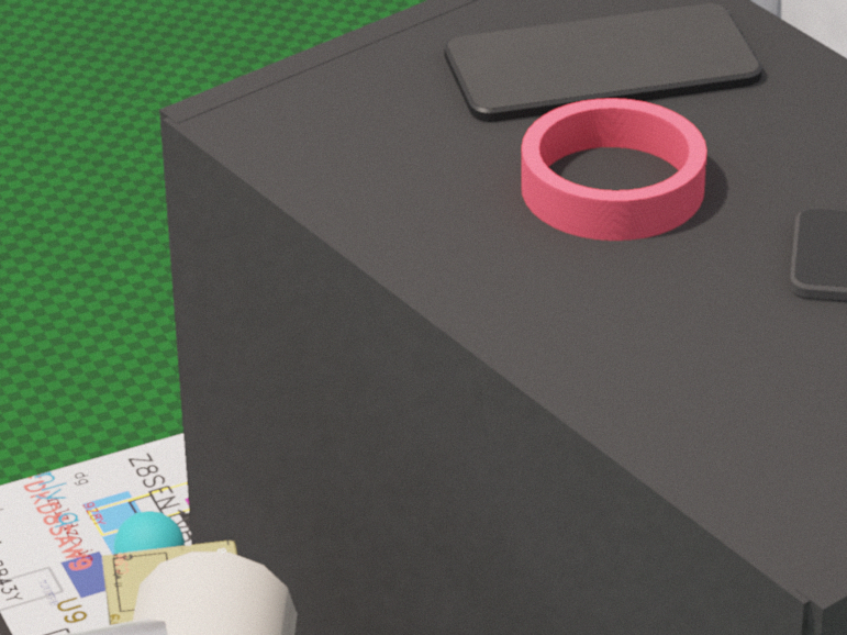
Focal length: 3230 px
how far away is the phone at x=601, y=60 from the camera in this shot 1.72 metres
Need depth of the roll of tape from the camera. 1.6 metres
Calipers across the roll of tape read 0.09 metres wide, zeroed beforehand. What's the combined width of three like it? 0.27 metres
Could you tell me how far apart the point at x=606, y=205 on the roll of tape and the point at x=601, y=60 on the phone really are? 0.15 metres
